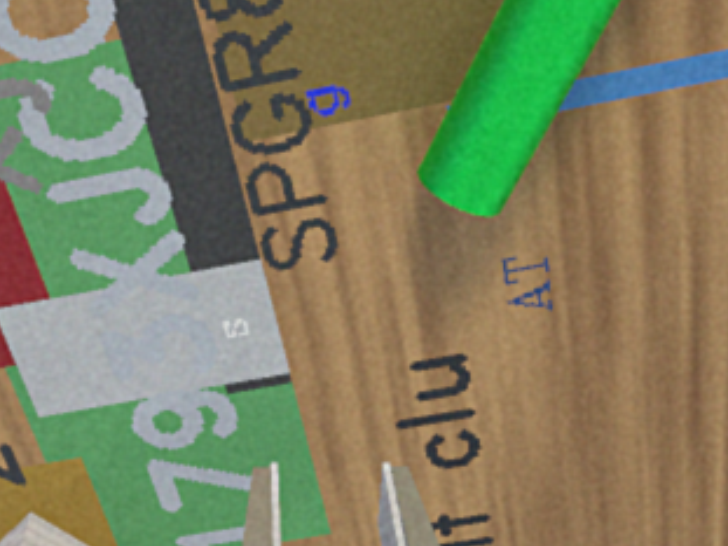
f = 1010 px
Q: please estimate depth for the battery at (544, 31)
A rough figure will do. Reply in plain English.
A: That's 0.14 metres.
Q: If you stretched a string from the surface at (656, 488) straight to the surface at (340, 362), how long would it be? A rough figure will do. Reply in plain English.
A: Close to 0.07 metres.
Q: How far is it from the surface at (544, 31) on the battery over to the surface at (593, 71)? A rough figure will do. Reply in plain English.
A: Looks like 0.02 metres.
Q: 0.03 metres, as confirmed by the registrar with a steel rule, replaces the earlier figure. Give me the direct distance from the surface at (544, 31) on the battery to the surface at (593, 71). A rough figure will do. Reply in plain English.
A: No need to estimate: it's 0.03 metres.
